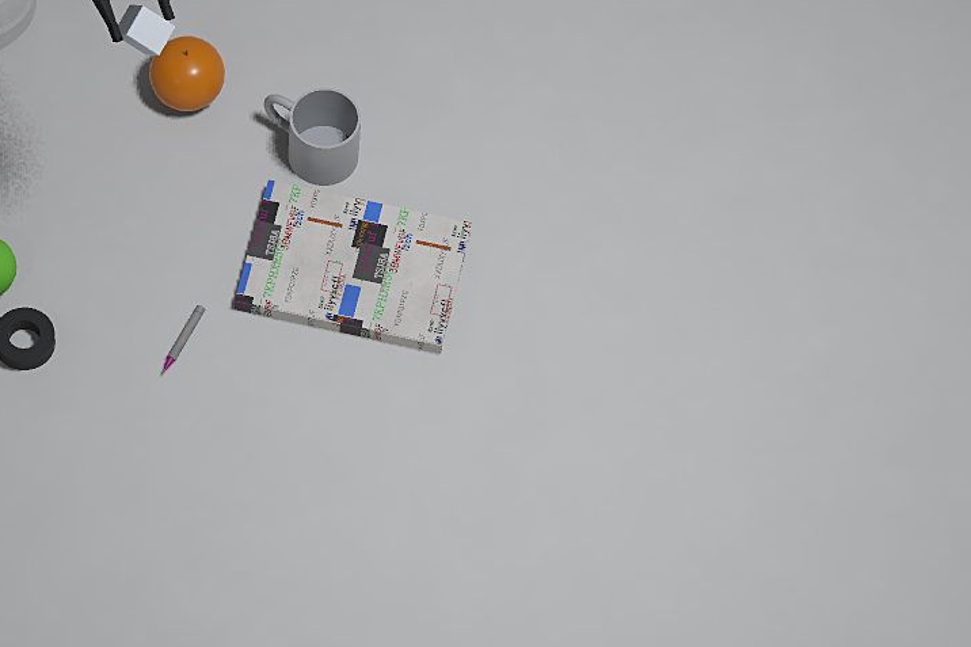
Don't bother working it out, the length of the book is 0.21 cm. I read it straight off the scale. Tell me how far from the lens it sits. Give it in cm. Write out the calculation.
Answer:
0.21 cm can't be right, so I'll go by the picture.
Physical span: about 21.4 cm
Endpoints: (251, 244), (456, 288)
Span in the image = sqrt((456 - 251)^2 + (288 - 244)^2) = 210 px
Focal length: about 4170 px
Distance = focal length * physical span / span in the image = 4170 * 21.4 / 210 = 424.9 cm
